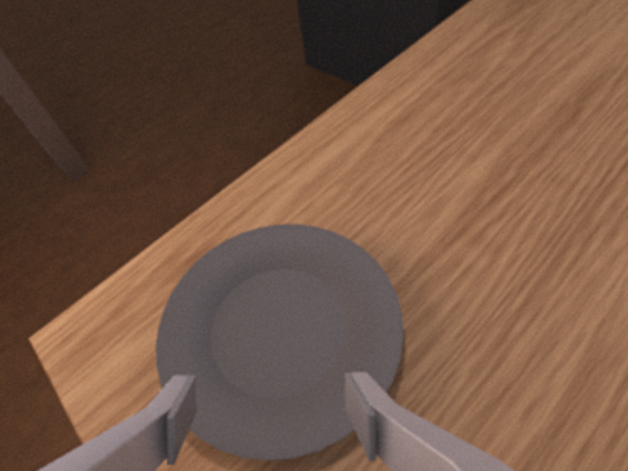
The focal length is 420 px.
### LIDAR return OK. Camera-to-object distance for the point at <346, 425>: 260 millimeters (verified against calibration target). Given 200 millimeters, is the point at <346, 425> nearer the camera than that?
No.

